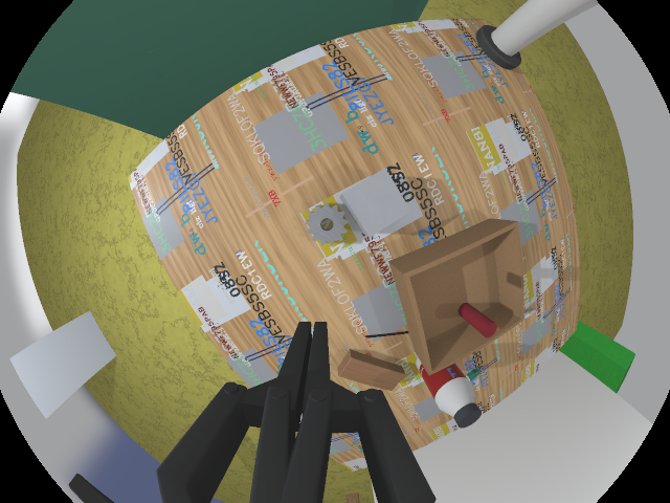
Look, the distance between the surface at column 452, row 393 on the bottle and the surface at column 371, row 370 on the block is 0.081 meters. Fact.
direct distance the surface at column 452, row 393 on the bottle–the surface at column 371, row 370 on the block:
0.081 meters
